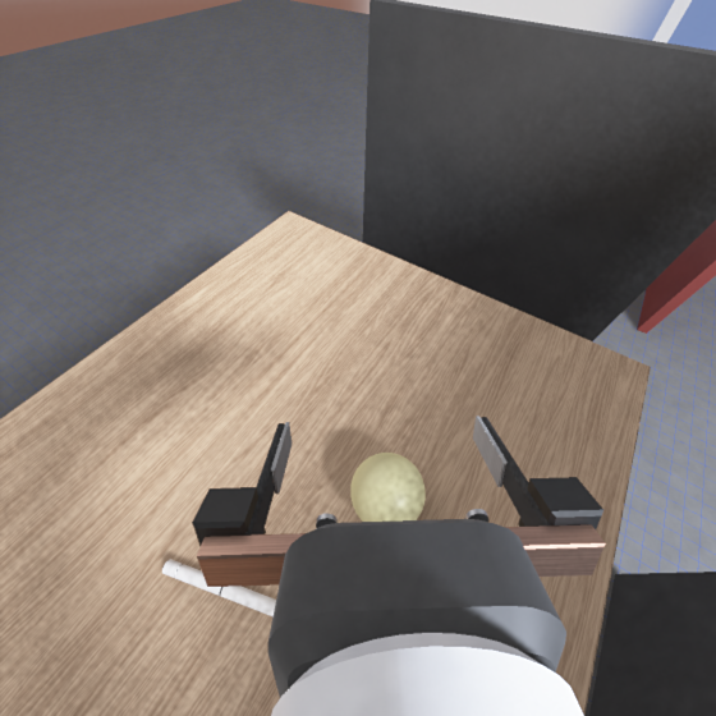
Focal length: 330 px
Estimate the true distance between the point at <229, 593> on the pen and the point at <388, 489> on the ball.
5.3 inches
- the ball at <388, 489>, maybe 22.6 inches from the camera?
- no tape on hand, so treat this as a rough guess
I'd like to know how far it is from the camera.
8.9 inches
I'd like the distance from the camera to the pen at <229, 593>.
9 inches
